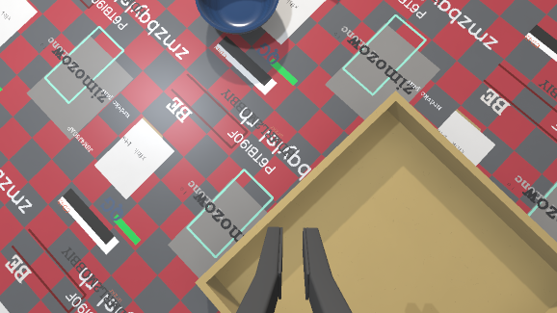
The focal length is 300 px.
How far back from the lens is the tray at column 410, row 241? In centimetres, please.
29.9 centimetres
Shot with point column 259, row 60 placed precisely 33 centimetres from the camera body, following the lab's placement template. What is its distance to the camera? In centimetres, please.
33 centimetres
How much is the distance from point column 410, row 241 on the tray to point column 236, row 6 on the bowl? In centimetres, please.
31 centimetres
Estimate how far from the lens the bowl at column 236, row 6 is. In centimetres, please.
33.5 centimetres
